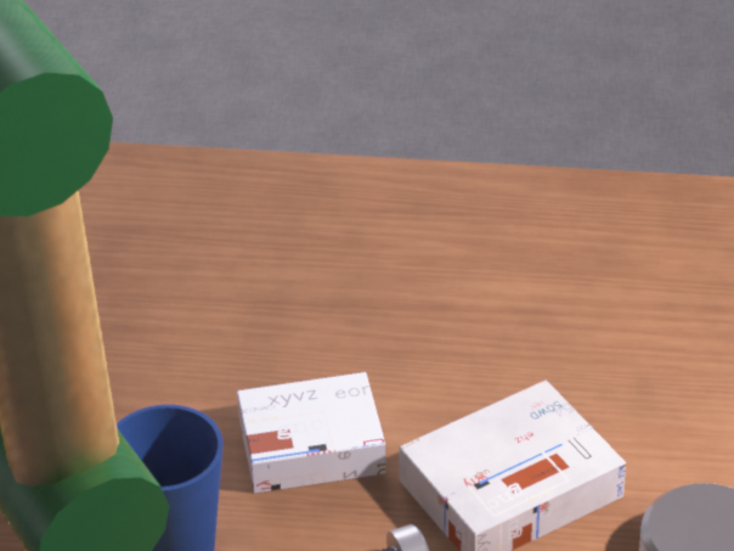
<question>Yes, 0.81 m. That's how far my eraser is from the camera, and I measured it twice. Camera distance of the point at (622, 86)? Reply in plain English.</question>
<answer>Approximately 3.12 m.</answer>
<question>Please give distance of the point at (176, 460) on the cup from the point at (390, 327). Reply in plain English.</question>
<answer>I'd say 0.23 m.</answer>
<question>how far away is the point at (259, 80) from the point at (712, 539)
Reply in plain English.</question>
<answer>Looks like 1.79 m.</answer>
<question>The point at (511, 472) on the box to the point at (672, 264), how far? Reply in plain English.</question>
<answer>About 0.27 m.</answer>
